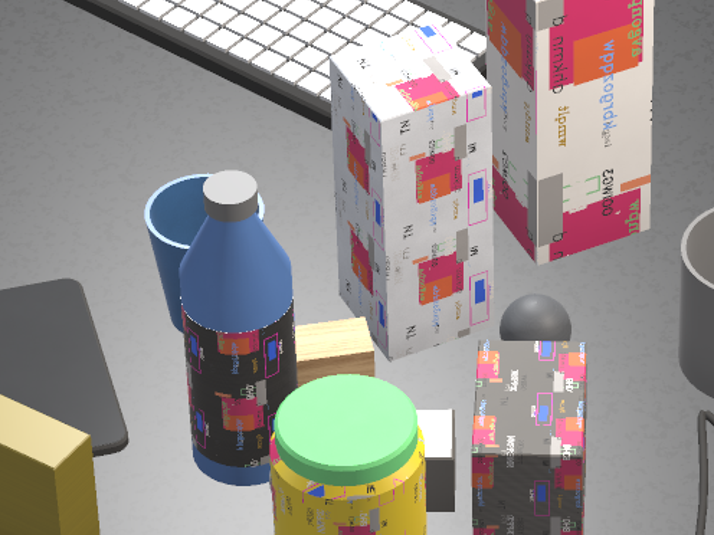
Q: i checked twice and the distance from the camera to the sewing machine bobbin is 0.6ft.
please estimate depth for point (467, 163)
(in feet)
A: Approx. 8.3ft
